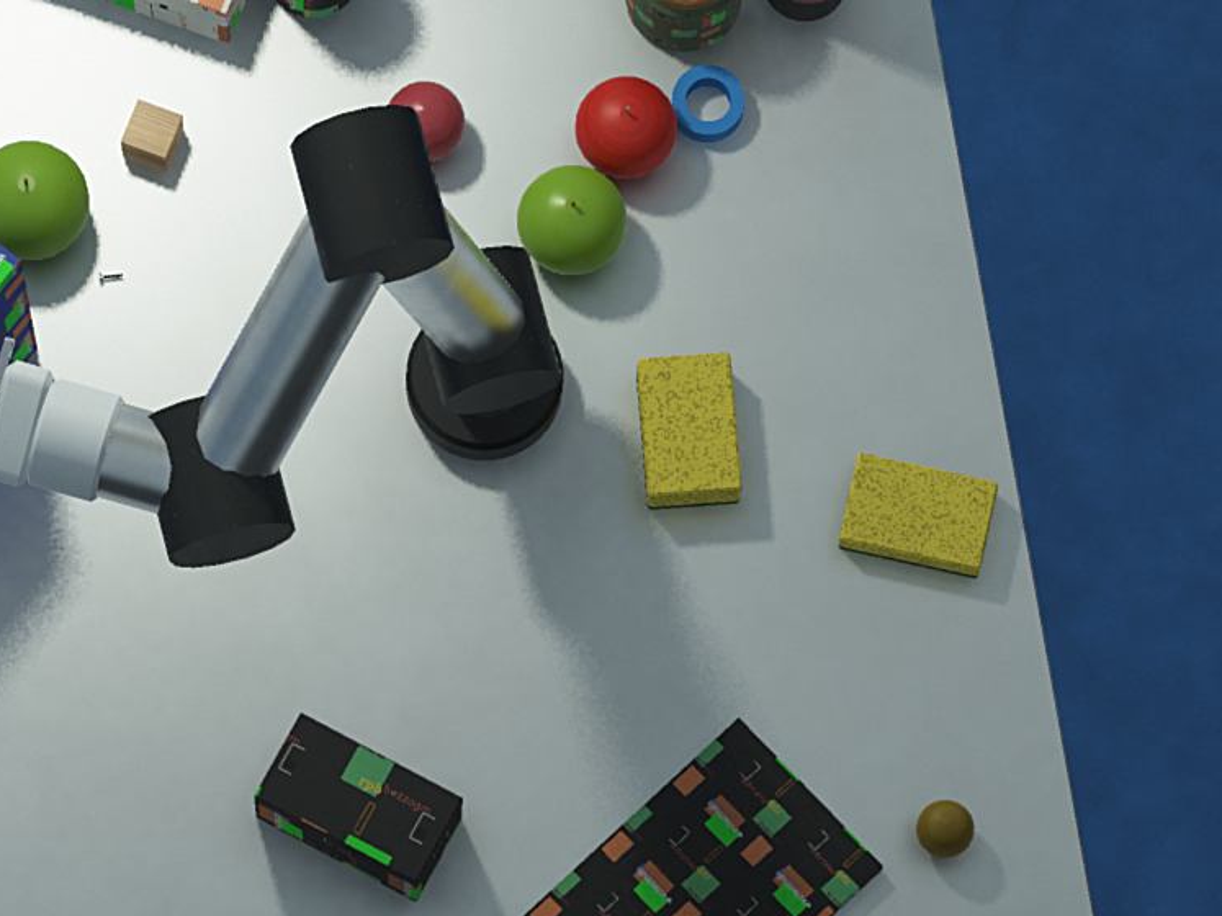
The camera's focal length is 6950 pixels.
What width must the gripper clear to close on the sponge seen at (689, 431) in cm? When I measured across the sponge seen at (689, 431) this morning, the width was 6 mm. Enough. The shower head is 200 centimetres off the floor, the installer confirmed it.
That 6 mm doesn't fit this picture. I'd estimate 6 centimetres.
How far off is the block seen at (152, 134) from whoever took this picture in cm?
The block seen at (152, 134) sits about 484 centimetres away.
